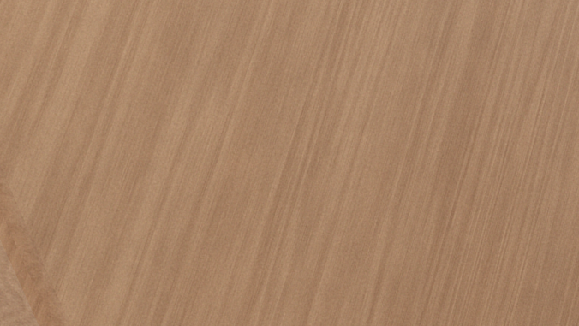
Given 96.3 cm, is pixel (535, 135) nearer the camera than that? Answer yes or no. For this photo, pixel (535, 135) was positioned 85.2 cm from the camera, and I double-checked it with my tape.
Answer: Yes.
